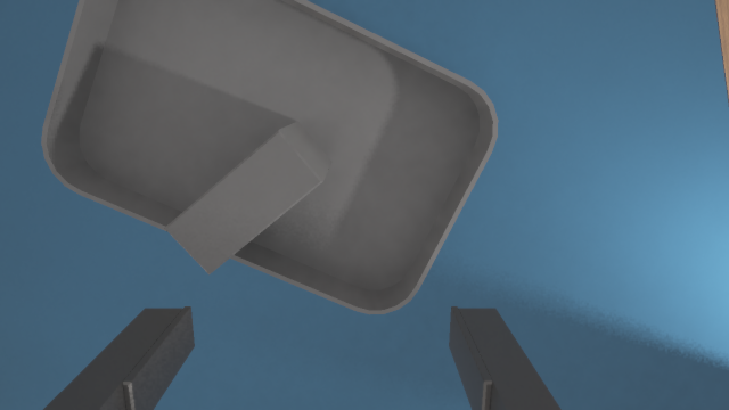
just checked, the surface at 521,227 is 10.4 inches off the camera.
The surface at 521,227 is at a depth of 10.4 inches.
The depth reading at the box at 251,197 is 7.7 inches.
